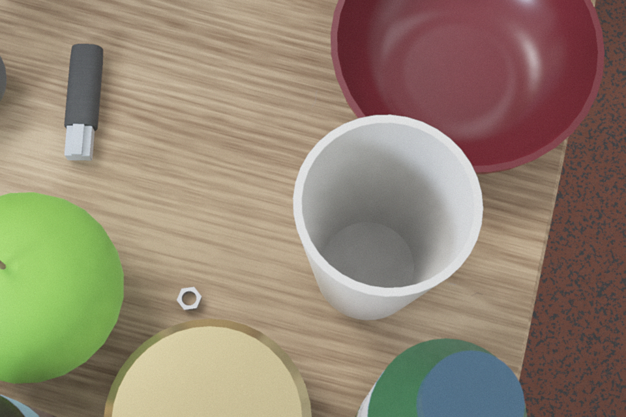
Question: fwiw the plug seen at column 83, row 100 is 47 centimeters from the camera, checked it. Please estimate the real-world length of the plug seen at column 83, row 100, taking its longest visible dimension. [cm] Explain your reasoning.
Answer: Depth = 47.0 cm, as given
Endpoints: (78, 160), (87, 43)
Span in the image = sqrt((87 - 78)**2 + (160 - 43)**2) = 117 px
Focal length ~ 1000 px
Real span = depth * span in the image / focal length = 47.0 * 117 / 1000 = 5.5 cm
